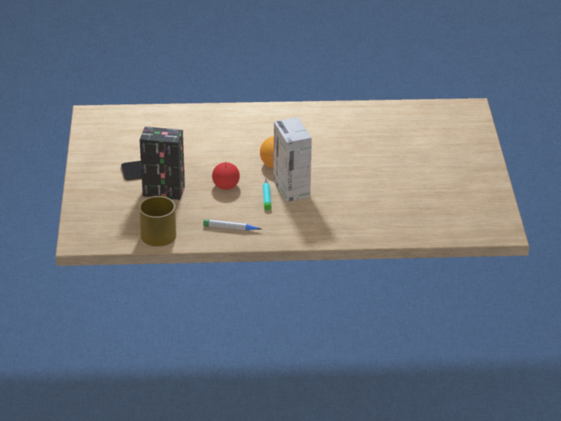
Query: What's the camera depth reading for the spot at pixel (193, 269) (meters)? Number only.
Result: 4.65
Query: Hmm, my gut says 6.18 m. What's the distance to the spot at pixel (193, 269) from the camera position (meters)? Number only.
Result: 4.65
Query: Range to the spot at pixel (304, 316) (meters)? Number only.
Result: 4.48
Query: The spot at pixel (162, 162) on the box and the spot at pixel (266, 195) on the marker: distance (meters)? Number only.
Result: 0.26
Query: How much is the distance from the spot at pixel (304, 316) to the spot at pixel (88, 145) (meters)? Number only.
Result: 0.98
